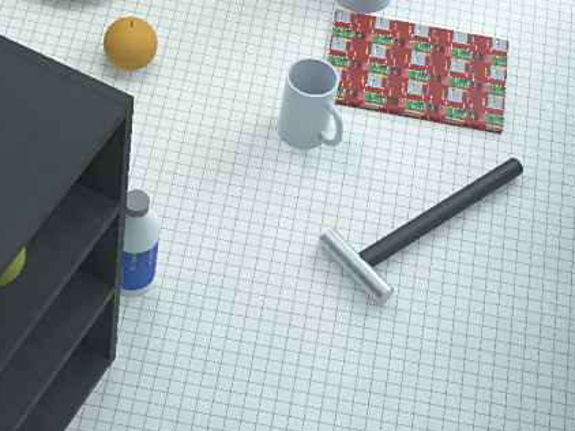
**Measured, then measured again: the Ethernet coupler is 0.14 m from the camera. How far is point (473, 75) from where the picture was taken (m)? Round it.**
2.2 m

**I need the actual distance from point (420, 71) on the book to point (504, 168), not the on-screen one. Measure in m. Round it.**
0.2 m

